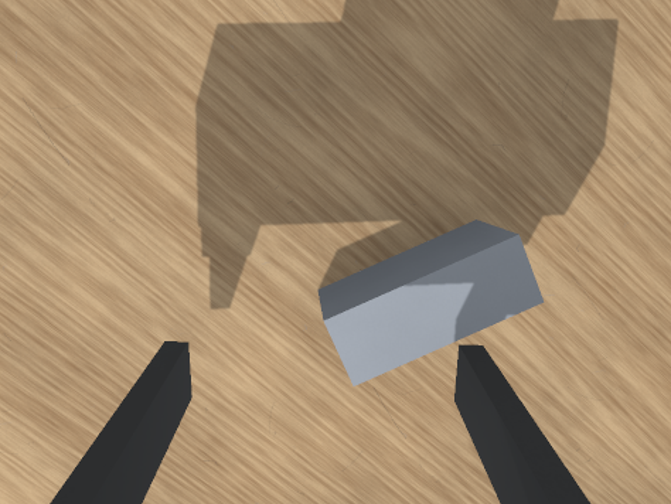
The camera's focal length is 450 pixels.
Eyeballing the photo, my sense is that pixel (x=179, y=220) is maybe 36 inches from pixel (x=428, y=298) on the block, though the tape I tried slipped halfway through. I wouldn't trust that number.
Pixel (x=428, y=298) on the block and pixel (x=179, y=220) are 3.7 inches apart.
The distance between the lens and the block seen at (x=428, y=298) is 5.8 inches.
